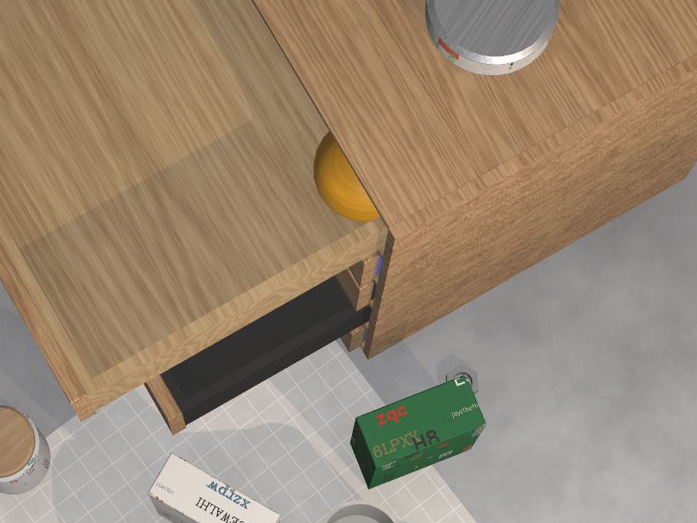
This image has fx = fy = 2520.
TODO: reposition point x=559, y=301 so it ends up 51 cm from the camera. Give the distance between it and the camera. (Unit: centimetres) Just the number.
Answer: 212
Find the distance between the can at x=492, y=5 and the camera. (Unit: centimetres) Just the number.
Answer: 160
